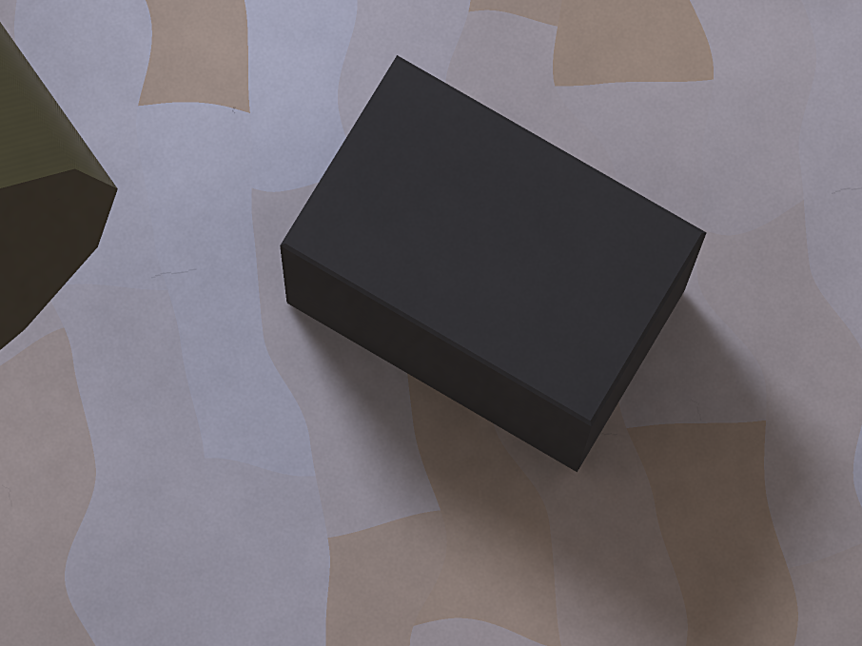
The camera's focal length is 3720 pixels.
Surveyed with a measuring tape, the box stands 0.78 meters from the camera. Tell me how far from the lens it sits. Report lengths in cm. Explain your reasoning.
Distance from the camera = 78.0 cm, as given
No estimate is needed, so the answer is 78.0 cm.
